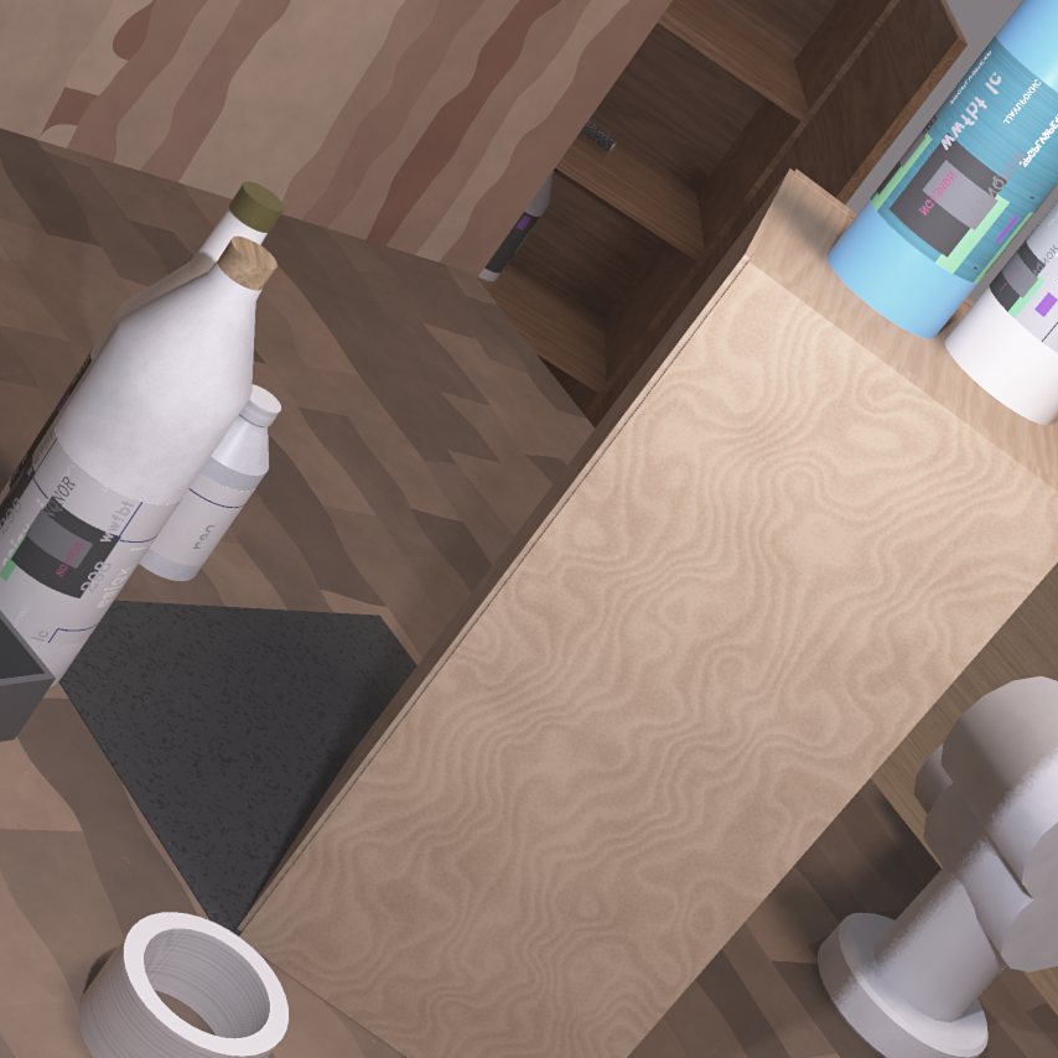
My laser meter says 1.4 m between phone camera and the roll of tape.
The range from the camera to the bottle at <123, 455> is 1.5 m.
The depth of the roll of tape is 1.4 m.
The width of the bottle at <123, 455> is 0.1 m.
